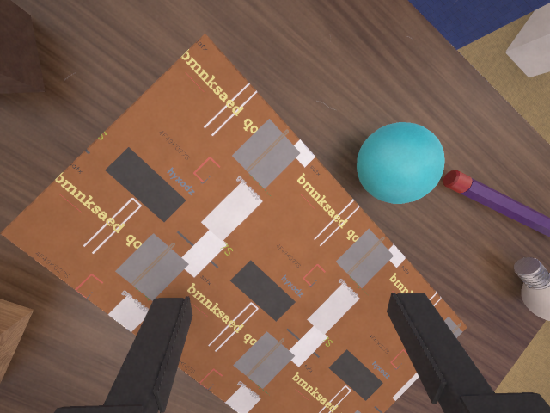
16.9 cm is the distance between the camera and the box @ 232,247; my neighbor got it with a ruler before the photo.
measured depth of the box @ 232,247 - 16.9 cm
